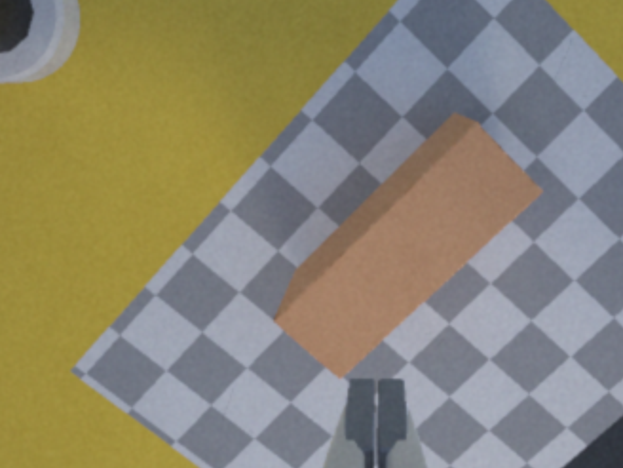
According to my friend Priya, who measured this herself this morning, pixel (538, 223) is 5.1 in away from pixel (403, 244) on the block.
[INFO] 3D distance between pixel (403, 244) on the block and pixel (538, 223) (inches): 5.1
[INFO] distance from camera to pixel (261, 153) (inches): 14
